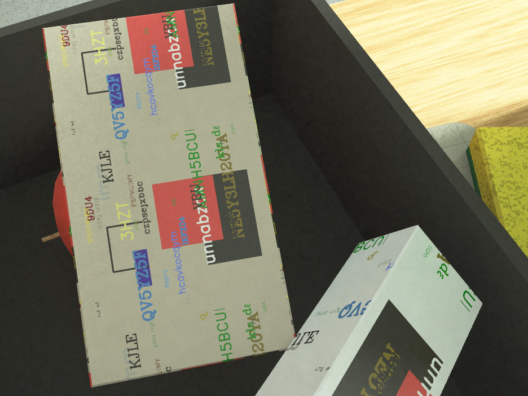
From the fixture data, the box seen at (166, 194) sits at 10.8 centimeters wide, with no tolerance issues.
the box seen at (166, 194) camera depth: 32.2 centimeters
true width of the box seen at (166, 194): 10.8 centimeters
